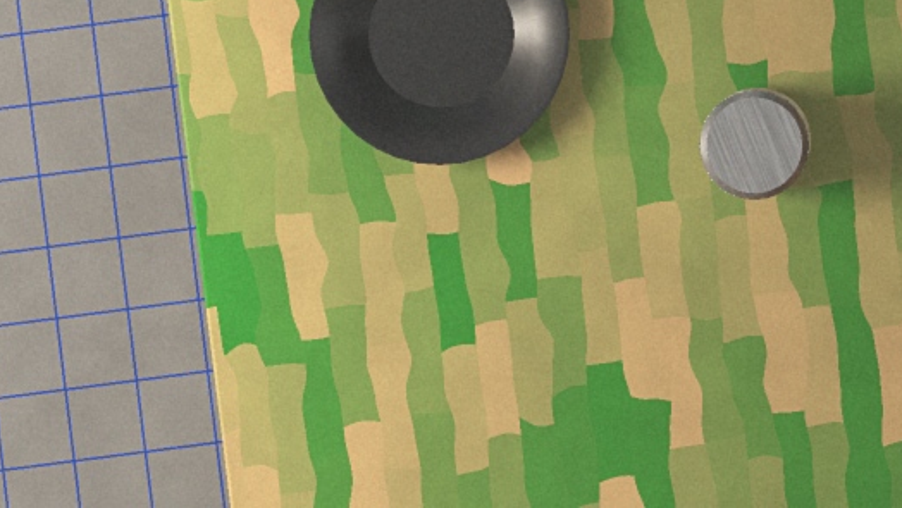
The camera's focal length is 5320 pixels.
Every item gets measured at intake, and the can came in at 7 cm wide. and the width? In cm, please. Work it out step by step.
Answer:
True size = 7.0 cm (your figure)
So the width is 7.0 cm.
